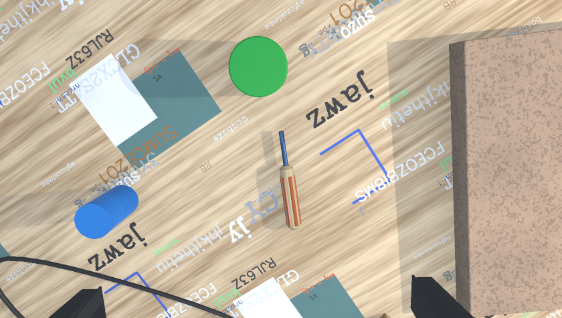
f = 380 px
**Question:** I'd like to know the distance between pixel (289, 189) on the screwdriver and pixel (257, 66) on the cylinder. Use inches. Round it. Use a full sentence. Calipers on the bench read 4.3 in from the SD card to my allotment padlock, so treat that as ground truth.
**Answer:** A string stretched from pixel (289, 189) on the screwdriver to pixel (257, 66) on the cylinder would measure 5 in.

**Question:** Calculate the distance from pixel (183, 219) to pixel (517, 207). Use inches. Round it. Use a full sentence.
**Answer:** The direct distance between pixel (183, 219) and pixel (517, 207) works out to 12 in.

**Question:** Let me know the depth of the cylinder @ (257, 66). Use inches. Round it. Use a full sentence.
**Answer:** Along the camera's viewing axis, the cylinder @ (257, 66) is 12 in out.

